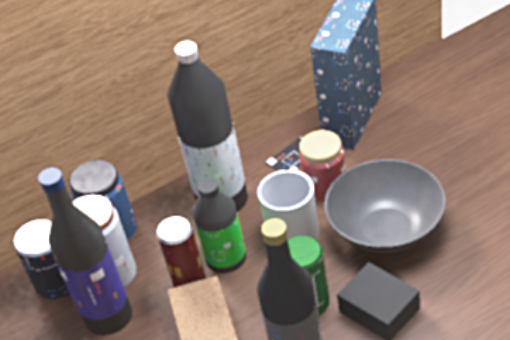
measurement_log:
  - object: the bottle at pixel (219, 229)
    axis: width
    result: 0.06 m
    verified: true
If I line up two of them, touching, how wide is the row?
0.12 m

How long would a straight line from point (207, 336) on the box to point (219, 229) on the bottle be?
approx. 0.17 m

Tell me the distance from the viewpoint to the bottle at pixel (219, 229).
approx. 1.52 m

